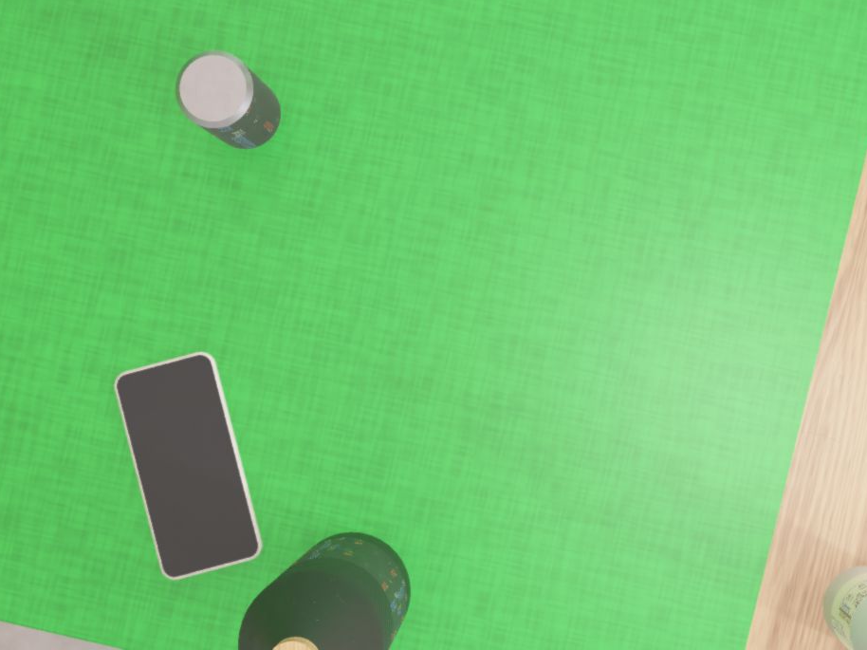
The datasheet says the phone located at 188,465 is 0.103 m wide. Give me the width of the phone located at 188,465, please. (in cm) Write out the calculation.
Real size ≈ 10.3 cm (given)
No estimate is needed, so the answer is 10.3 cm.
